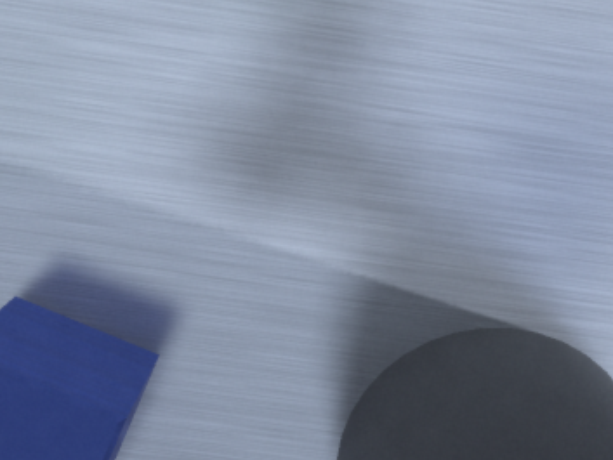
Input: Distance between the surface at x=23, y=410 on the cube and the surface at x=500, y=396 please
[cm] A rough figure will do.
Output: 11 centimetres
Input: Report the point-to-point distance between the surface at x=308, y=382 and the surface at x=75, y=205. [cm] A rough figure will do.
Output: 8 centimetres
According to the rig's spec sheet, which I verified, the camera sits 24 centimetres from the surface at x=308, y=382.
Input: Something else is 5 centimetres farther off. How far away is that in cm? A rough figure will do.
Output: 29 centimetres
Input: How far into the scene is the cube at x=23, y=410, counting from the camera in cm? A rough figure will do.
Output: 20 centimetres
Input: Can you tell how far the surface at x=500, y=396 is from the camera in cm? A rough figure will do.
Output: 19 centimetres
